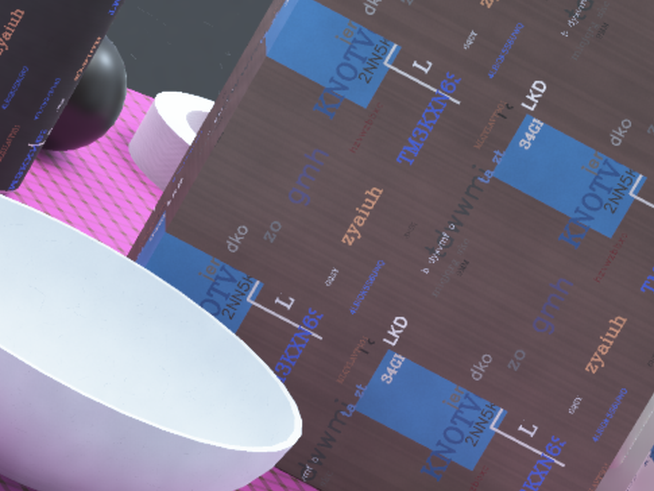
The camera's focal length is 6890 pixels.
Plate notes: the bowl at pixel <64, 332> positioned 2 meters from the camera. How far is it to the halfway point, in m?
1 meter

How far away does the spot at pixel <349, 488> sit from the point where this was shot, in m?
around 2.06 meters

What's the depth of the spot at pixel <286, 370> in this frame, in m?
around 2.05 meters

